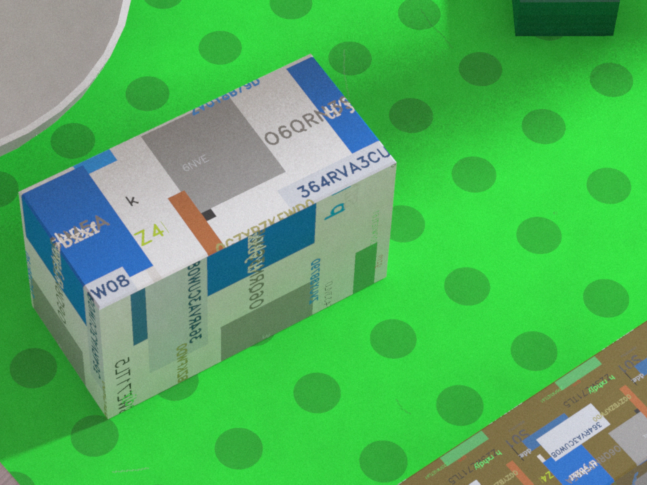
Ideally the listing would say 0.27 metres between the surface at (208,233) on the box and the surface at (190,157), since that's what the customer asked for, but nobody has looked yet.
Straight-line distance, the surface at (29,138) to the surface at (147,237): 0.09 metres.
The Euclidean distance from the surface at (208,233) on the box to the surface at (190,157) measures 0.03 metres.
